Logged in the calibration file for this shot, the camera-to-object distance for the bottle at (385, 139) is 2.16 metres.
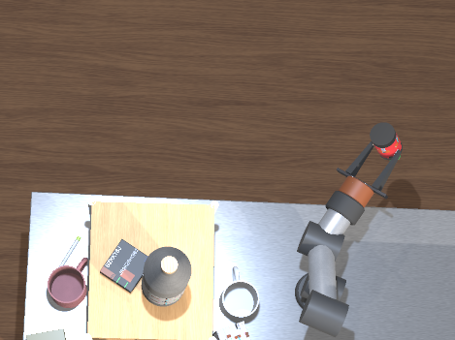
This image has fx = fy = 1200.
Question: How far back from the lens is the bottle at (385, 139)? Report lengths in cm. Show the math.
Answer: Distance ≈ 216.0 cm (as stated)
Answer: 216.0 cm
